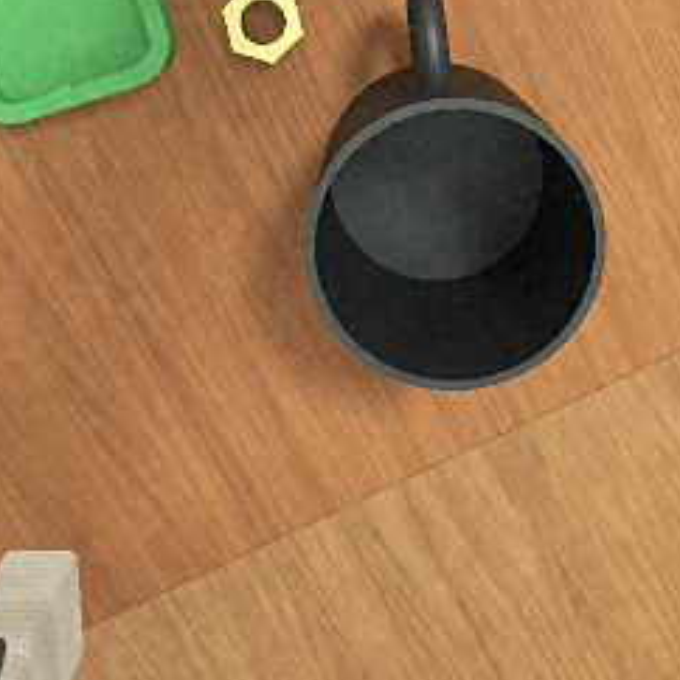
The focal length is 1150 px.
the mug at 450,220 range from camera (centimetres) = 43
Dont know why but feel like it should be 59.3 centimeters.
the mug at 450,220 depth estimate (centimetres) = 43
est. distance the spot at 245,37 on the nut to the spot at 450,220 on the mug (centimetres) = 10.2
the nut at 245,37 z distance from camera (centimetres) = 40.1
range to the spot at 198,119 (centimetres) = 42.5
